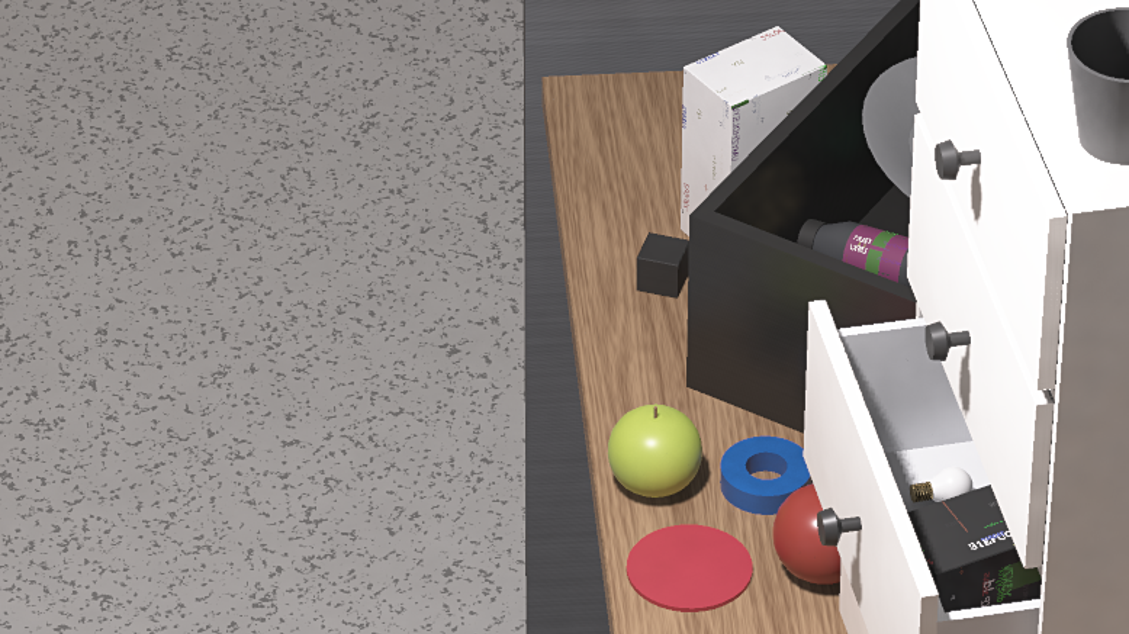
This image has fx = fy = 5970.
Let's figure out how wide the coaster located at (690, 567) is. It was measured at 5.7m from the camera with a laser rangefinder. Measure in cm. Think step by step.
Distance from the camera ≈ 570.0 cm (from the question)
Edge pixels: (627, 567), (752, 567)
Size in pixels = 752 − 627 = 125 px
Real size = distance from the camera × size in pixels ÷ focal length = 570.0 × 125 ÷ 5970 = 11.9 cm
